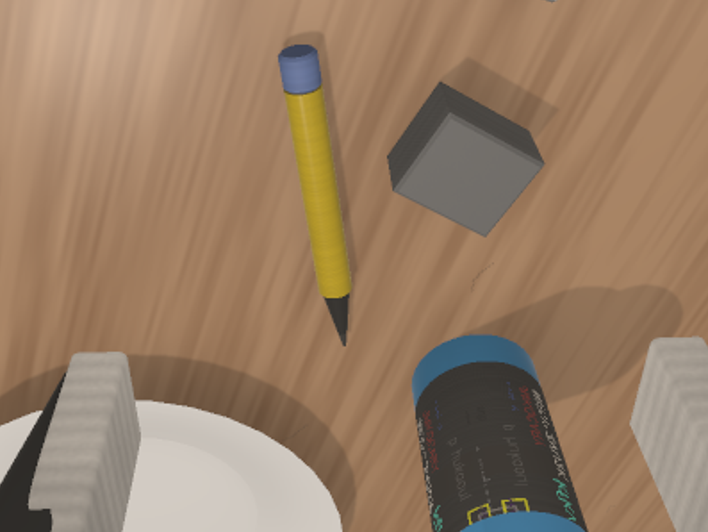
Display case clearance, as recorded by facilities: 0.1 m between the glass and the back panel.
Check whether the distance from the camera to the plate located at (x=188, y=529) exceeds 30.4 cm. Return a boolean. True
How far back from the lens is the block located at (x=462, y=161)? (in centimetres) About 25.8 cm
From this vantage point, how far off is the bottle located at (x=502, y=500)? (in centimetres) About 27 cm
